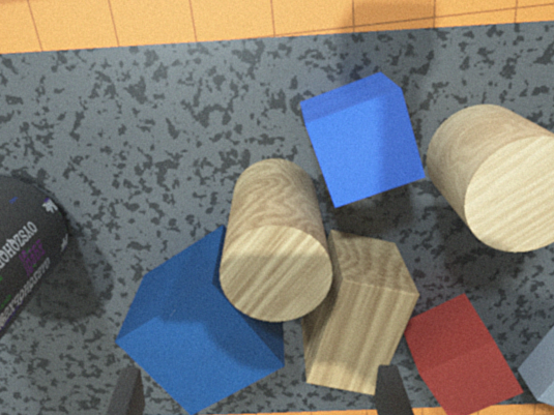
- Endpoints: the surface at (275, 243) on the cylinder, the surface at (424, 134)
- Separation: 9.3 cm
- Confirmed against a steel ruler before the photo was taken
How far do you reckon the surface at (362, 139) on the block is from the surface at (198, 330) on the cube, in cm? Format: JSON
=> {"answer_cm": 9.7}
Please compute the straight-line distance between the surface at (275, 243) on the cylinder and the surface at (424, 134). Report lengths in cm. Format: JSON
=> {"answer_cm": 9.3}
